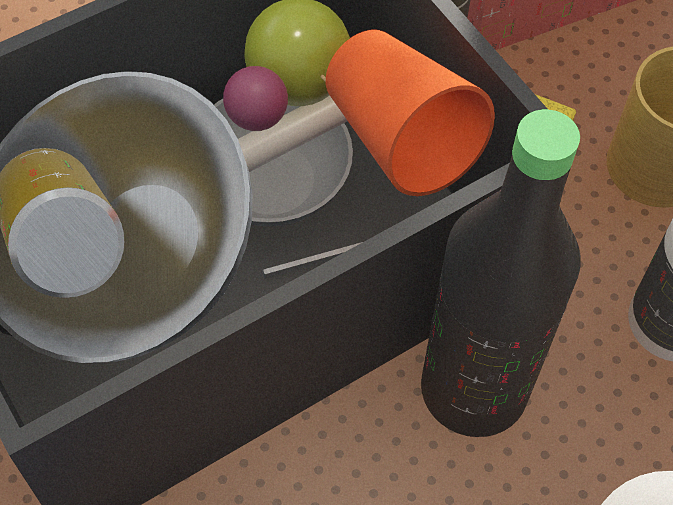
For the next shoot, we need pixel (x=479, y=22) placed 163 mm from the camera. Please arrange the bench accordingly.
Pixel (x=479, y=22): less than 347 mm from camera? no
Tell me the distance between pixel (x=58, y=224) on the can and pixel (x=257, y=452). 225 mm
